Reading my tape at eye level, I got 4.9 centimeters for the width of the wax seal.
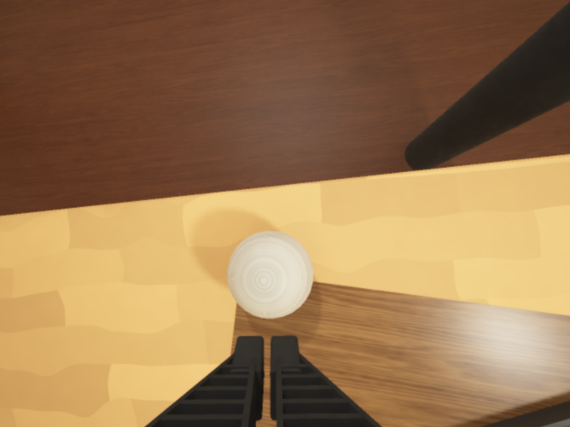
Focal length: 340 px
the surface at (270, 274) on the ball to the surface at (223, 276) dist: 8.5 centimeters
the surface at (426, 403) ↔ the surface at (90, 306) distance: 30.7 centimeters
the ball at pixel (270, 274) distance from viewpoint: 23.5 centimeters
